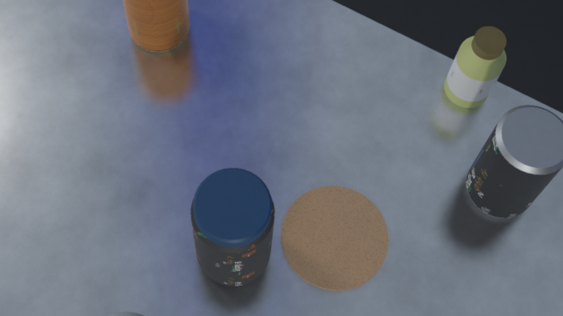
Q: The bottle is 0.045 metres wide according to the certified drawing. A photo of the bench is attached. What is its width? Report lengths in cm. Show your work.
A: Actual span ≈ 4.5 cm, as given
There's nothing to calculate: the width is 4.5 cm.
